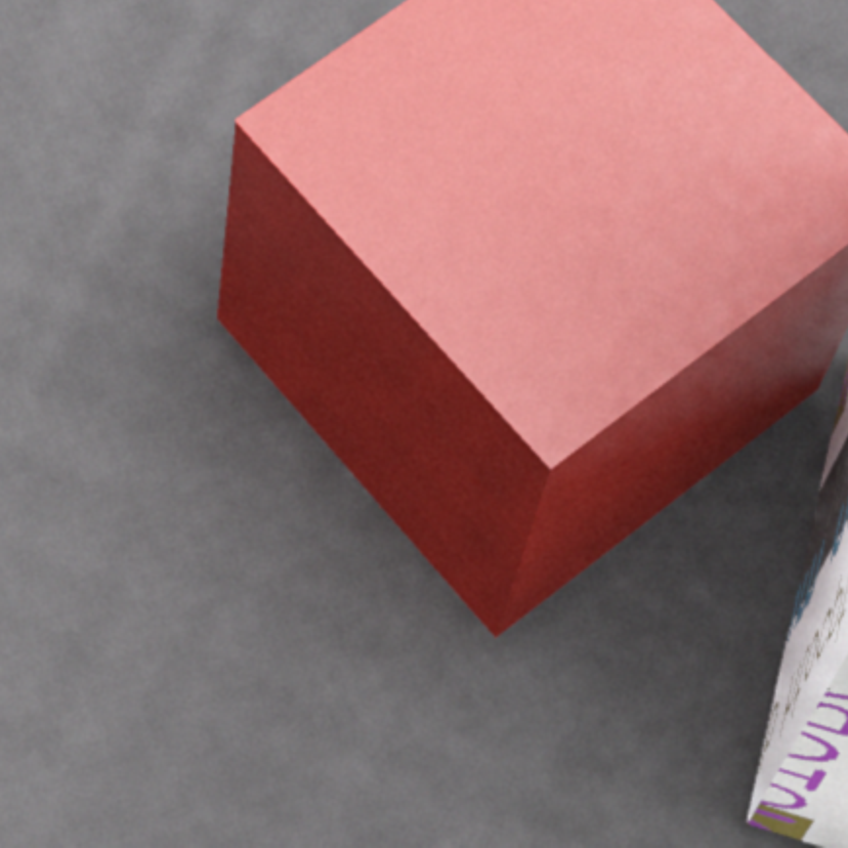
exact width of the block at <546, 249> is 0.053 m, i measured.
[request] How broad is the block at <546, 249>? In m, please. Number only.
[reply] 0.053
